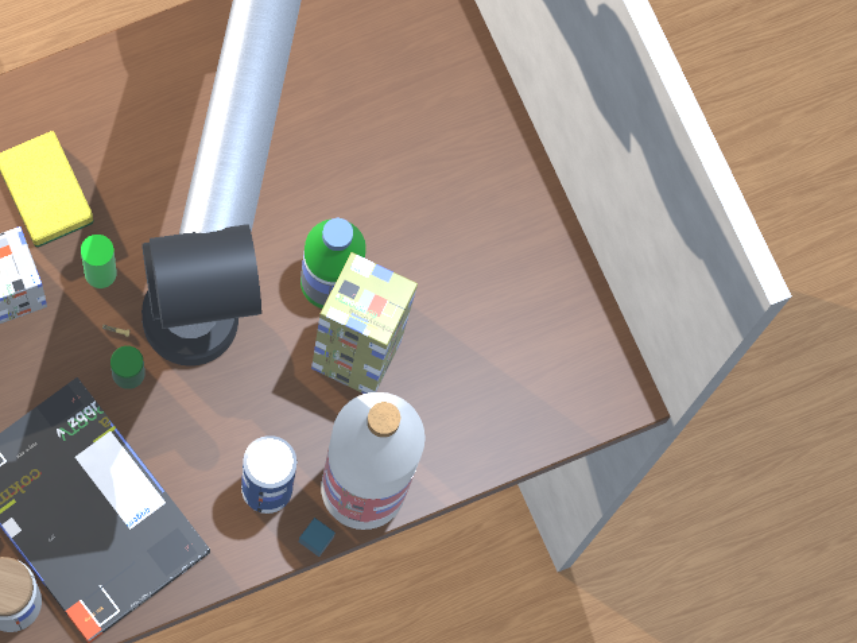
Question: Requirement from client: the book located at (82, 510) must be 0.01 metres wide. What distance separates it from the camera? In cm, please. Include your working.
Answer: Actual span ~ 15.5 cm
Endpoints: (23, 554), (143, 463)
Span in the image = sqrt((143 - 23)**2 + (554 - 463)**2) = 151 px
Focal length ~ 2460 px
Depth = focal length * actual span / span in the image = 2460 * 15.5 / 151 = 252.5 cm
